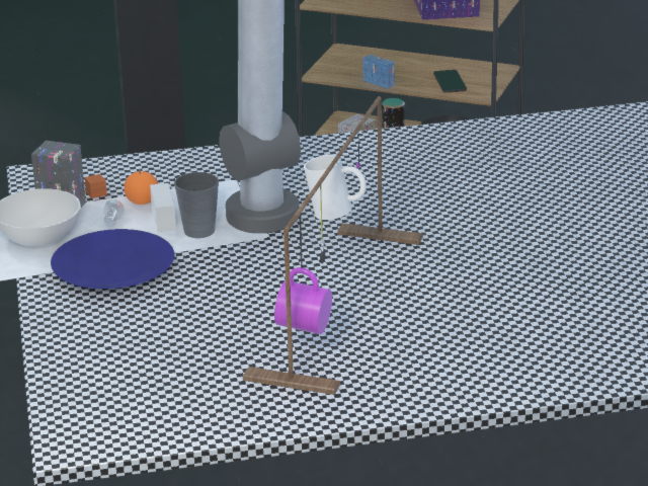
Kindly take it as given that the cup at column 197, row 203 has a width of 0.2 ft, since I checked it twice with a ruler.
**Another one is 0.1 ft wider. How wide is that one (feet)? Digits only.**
0.3

